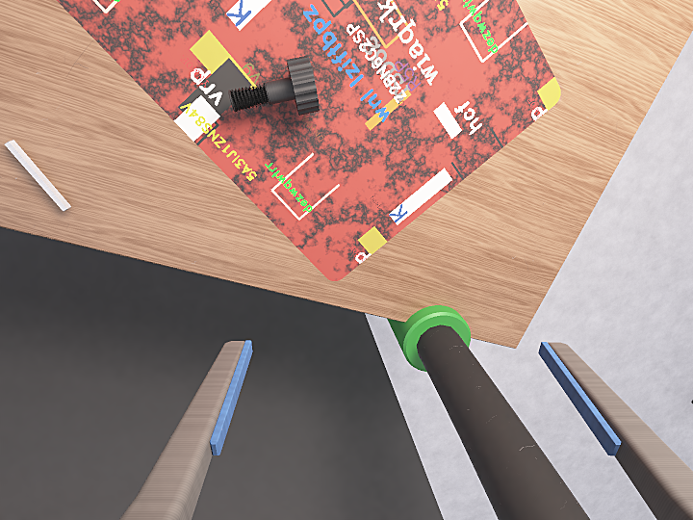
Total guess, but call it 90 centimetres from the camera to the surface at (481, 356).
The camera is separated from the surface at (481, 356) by 159 centimetres.
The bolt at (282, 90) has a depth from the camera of 36 centimetres.
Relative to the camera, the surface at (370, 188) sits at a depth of 44 centimetres.
